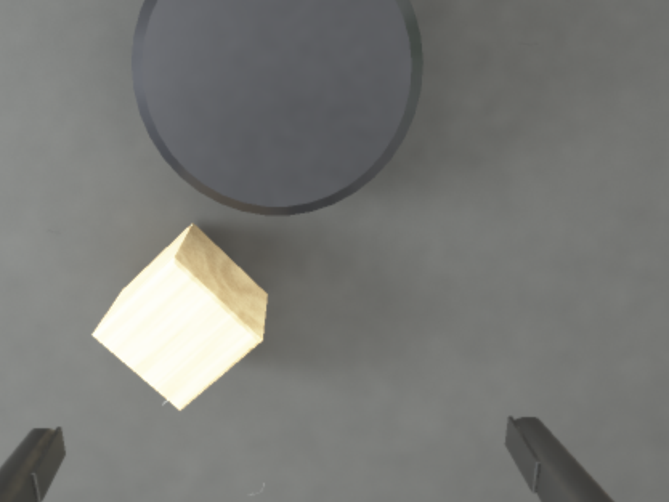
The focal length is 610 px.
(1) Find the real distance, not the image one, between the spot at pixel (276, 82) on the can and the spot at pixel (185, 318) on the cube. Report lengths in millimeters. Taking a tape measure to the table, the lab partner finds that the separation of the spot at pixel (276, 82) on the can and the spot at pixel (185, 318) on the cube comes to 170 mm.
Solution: 170 mm.
